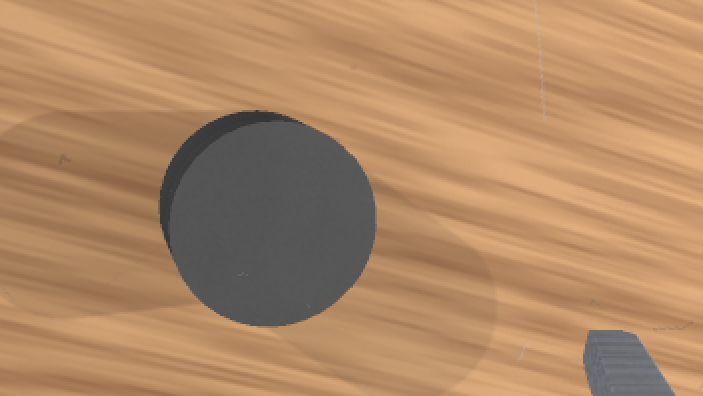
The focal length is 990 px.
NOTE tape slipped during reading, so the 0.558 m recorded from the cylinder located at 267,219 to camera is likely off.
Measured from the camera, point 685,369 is 0.239 m away.
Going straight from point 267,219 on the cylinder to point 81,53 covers 0.048 m.
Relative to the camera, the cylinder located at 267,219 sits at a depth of 0.183 m.
